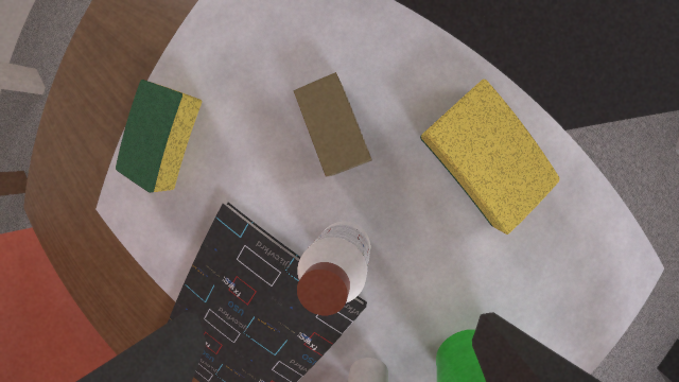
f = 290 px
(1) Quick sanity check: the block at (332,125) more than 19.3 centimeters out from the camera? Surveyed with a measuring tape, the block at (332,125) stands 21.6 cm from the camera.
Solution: Yes
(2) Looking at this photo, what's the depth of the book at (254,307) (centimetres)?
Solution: Approx. 26.4 centimeters
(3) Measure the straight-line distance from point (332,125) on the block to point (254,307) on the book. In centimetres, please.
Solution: Approx. 19.2 centimeters
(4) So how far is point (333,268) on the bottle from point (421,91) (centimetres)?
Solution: Approx. 16.9 centimeters
